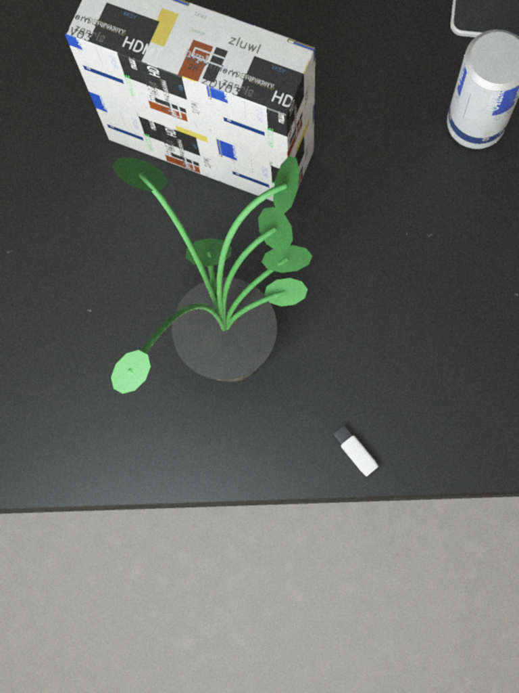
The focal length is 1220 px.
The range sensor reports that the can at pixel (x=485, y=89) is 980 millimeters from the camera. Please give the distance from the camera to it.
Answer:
980 millimeters
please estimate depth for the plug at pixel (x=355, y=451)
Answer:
1041 millimeters
